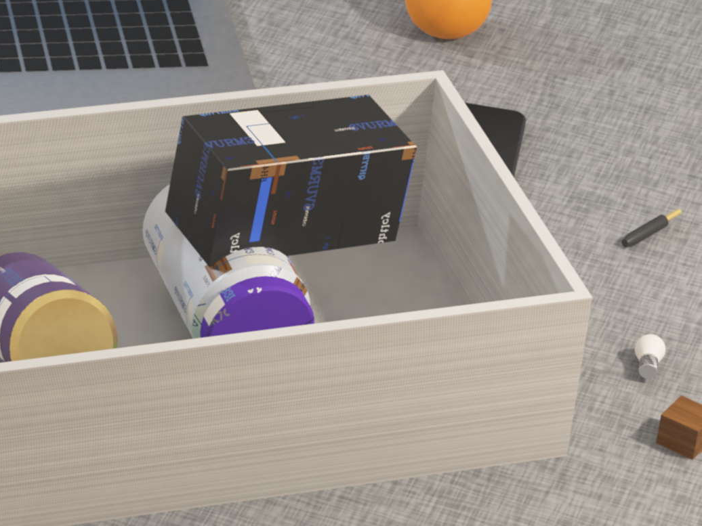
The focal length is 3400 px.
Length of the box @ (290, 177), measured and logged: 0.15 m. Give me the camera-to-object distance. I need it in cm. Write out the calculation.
Physical size = 15.0 cm (given)
Edge pixels: (168, 194), (412, 166)
Size in the image = √((412 - 168)² + (194 - 166)²) = 246 px
Depth = focal length × physical size / size in the image = 3400 × 15.0 / 246 = 207.3 cm
